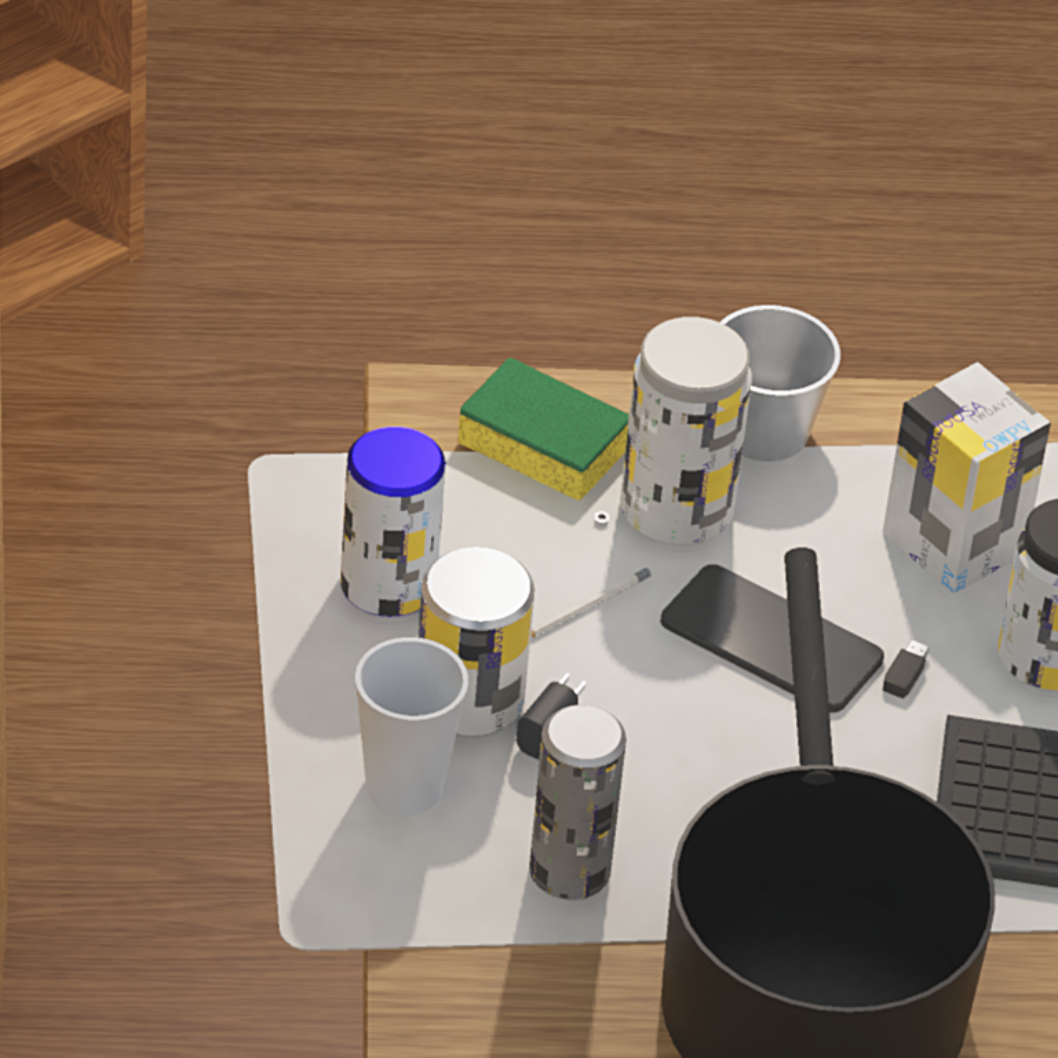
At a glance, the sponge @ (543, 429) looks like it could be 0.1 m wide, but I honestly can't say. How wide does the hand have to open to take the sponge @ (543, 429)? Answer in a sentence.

The span of the sponge @ (543, 429) from edge to edge is 0.07 m.

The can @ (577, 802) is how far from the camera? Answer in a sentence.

The distance from the camera to the can @ (577, 802) is 3.06 m.

